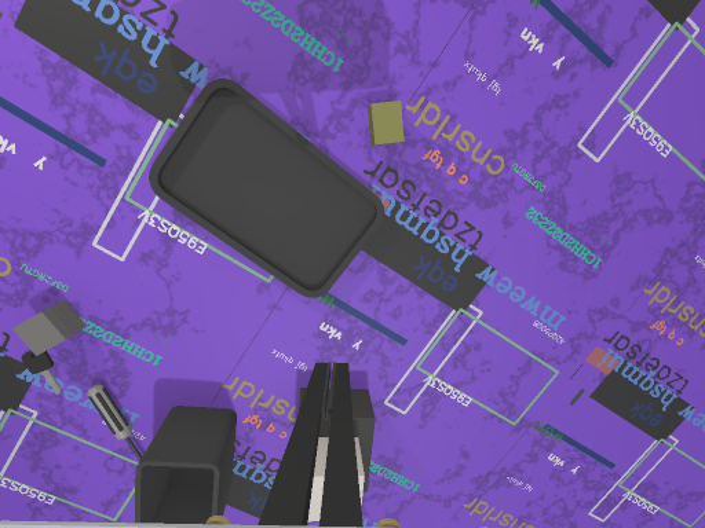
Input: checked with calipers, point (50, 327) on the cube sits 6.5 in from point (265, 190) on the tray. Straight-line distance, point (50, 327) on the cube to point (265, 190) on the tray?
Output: 6.5 in.
